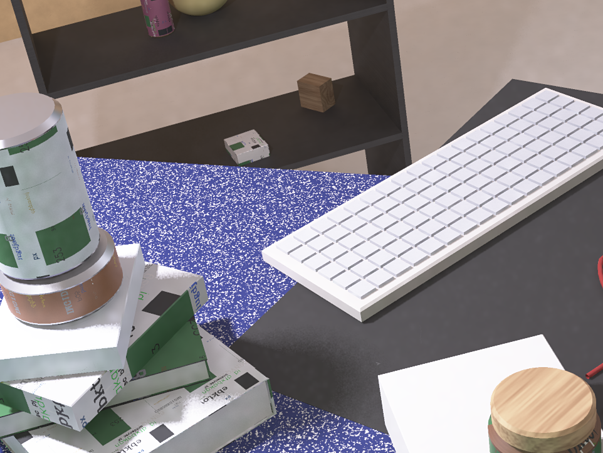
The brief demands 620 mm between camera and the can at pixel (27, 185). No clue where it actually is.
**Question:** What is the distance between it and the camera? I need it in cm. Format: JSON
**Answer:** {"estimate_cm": 76.1}

